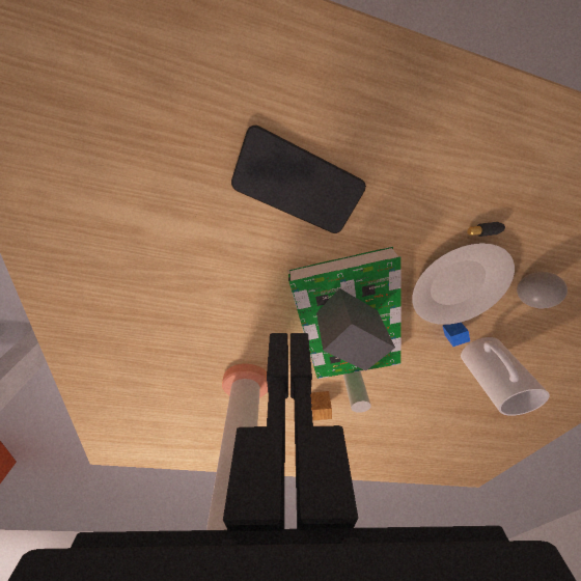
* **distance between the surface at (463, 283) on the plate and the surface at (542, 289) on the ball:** 9.2 centimeters
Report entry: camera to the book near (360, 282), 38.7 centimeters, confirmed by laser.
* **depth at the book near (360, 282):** 38.7 centimeters
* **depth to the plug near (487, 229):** 36.2 centimeters
